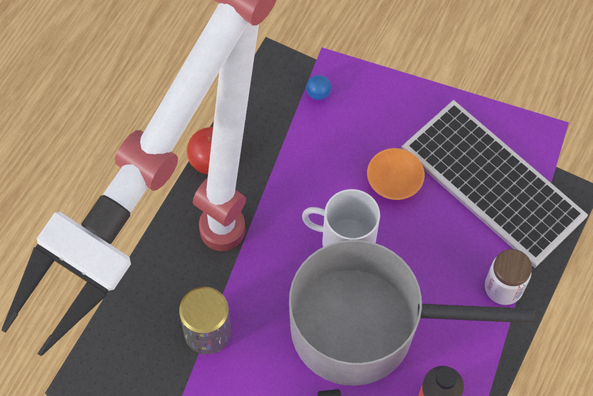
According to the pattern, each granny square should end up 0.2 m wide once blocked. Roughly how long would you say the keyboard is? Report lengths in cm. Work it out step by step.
Distance from the camera ≈ 208.3 cm
Endpoints: (427, 123), (561, 241)
Size in the image = √((561 − 427)² + (241 − 123)²) = 179 px
Focal length ≈ 1250 px
Actual size = distance from the camera × size in the image / focal length = 208.3 × 179 / 1250 = 29.8 cm
